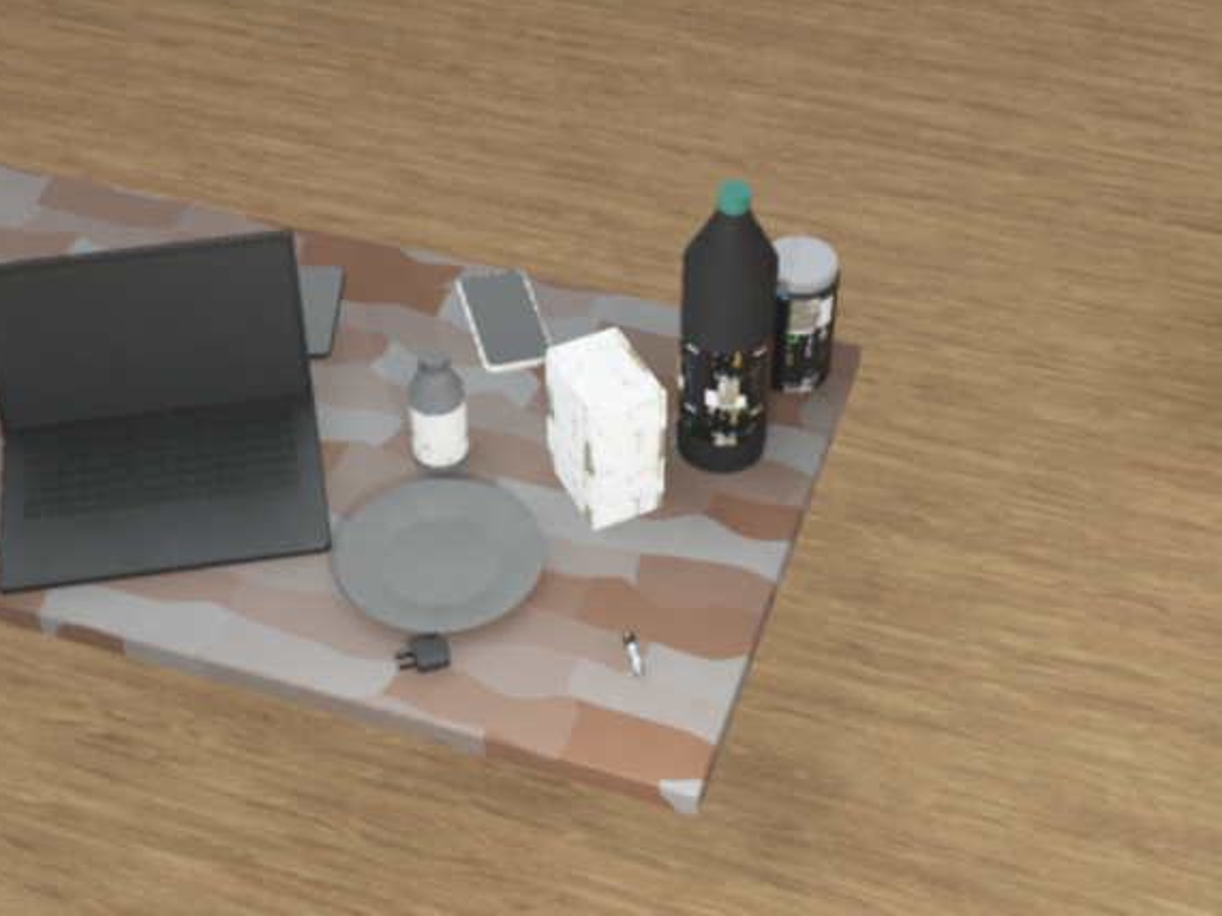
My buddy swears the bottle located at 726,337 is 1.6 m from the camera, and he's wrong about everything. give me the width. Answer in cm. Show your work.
Distance ≈ 188.1 cm
Endpoints: (681, 324), (773, 329)
Apparent span = √((773 - 681)² + (329 - 324)²) = 92 px
Focal length ≈ 2040 px
Physical span = distance × apparent span / focal length = 188.1 × 92 / 2040 = 8.5 cm
